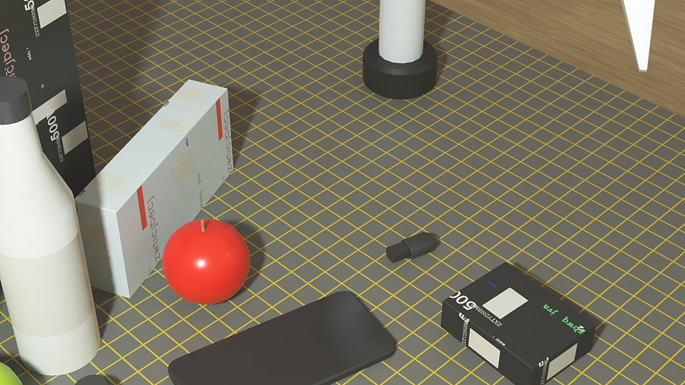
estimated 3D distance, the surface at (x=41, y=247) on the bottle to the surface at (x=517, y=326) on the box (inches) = 13.5
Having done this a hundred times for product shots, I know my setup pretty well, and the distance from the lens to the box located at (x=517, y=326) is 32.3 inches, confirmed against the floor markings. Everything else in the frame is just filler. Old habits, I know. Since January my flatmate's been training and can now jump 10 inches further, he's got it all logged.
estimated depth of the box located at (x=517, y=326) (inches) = 32.3
